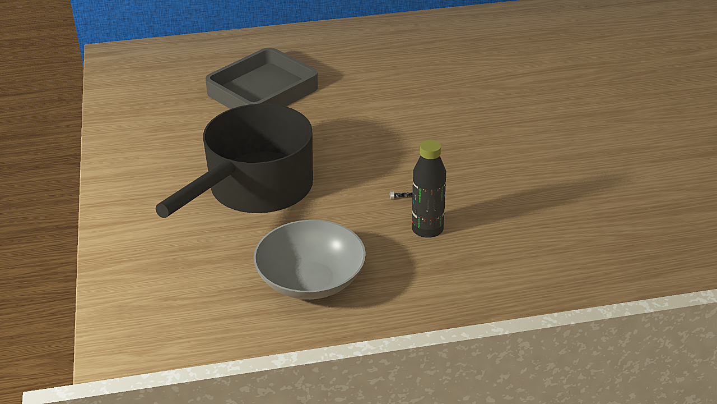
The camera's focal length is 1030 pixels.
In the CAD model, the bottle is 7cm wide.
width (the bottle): 7cm
